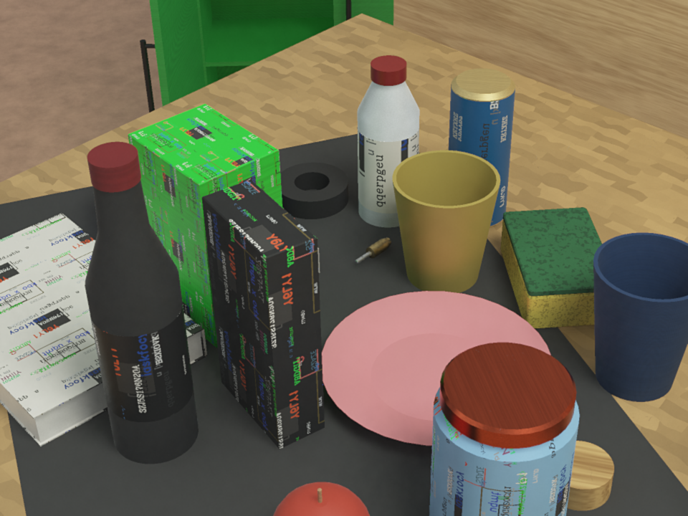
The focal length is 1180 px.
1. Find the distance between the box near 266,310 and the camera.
75.4 centimetres
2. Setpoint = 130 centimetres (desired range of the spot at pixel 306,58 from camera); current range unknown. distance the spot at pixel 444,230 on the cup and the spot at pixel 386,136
11.7 centimetres
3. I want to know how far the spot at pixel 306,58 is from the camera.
130.7 centimetres
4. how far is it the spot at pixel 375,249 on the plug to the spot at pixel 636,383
25.8 centimetres
